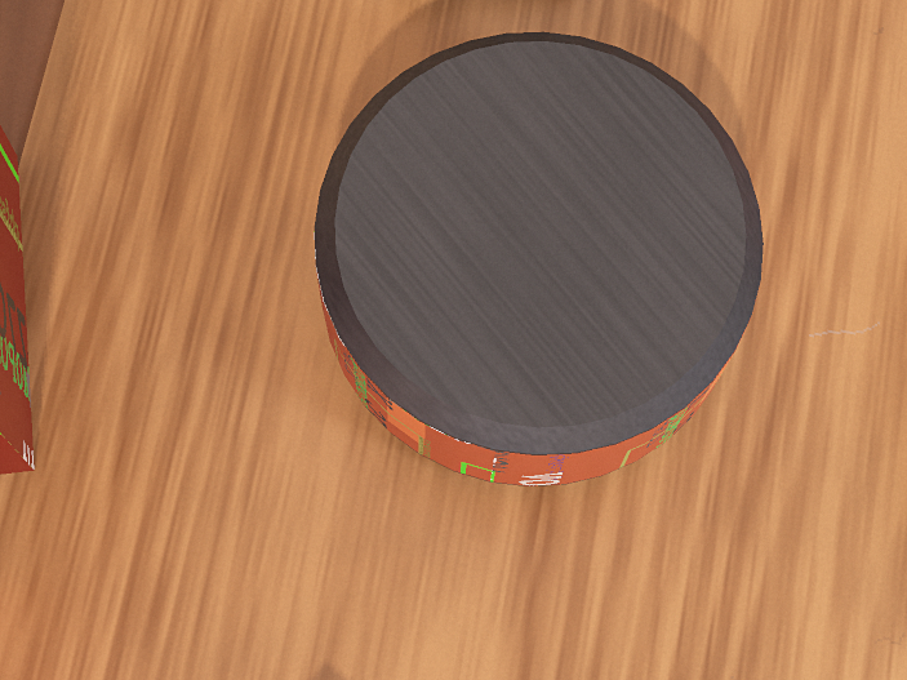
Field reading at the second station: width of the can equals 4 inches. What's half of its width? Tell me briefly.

That comes to 2 inches.

